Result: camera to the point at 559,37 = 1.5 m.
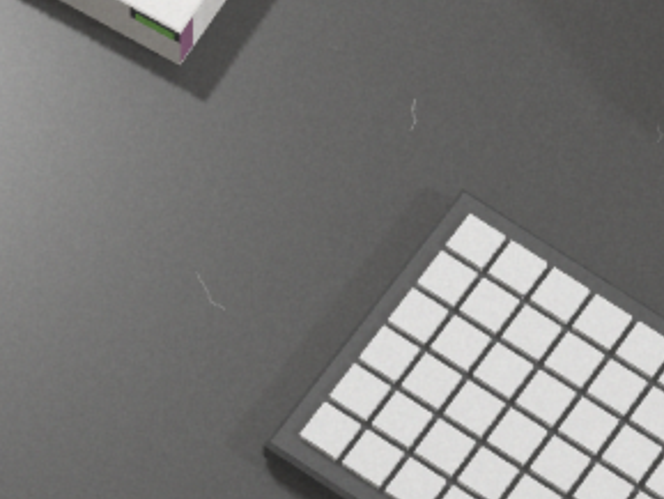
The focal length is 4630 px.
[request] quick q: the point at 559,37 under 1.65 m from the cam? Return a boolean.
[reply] True
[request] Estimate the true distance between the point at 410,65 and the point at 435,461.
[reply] 0.15 m.
